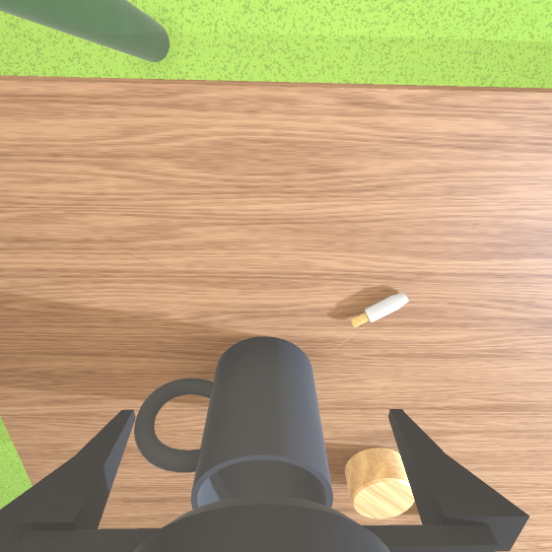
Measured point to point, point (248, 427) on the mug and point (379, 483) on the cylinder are 0.15 m apart.
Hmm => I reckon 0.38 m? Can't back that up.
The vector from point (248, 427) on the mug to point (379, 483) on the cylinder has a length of 0.15 m.
